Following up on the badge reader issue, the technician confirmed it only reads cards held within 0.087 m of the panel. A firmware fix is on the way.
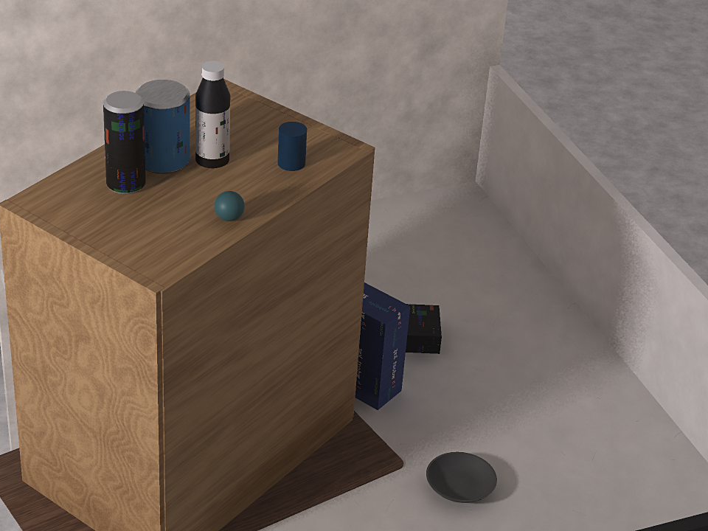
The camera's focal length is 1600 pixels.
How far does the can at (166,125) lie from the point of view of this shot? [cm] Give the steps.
Real span ≈ 12.6 cm
Edges: (161, 80), (172, 172)
Span in the image = √((172 − 161)² + (172 − 80)²) = 93 px
Distance = focal length × real span / span in the image = 1600 × 12.6 / 93 = 216.8 cm
